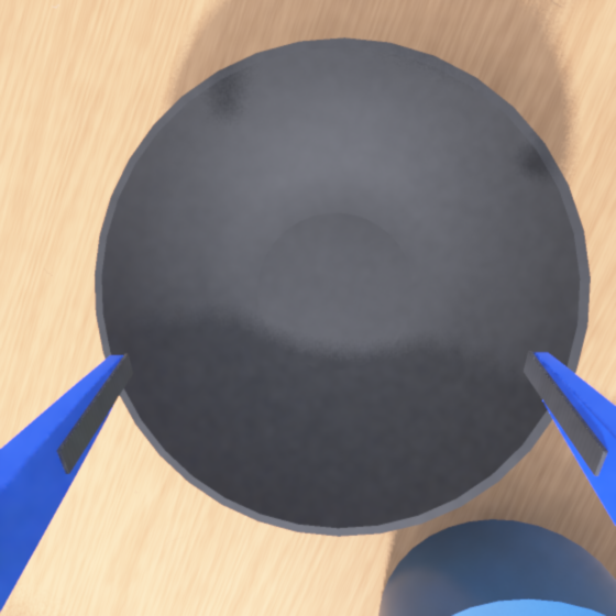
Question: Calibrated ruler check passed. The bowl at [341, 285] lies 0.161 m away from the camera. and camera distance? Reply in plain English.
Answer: The camera is separated from the bowl at [341, 285] by 0.161 m.

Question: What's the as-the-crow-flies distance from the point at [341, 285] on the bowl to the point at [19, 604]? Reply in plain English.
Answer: A straight line from the point at [341, 285] on the bowl to the point at [19, 604] would be 0.205 m long.

